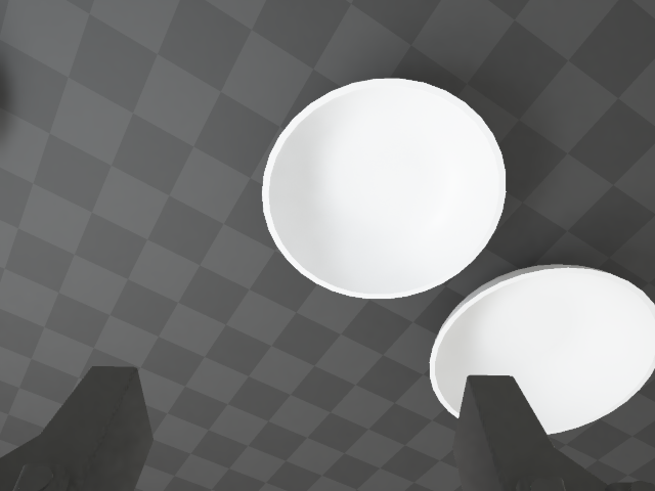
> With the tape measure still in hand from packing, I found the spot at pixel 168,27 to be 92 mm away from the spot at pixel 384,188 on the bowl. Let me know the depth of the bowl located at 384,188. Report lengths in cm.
approximately 18.8 centimeters
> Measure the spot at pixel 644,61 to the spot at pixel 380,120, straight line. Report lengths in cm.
approximately 8.8 centimeters
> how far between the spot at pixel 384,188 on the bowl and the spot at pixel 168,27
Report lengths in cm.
9.2 centimeters
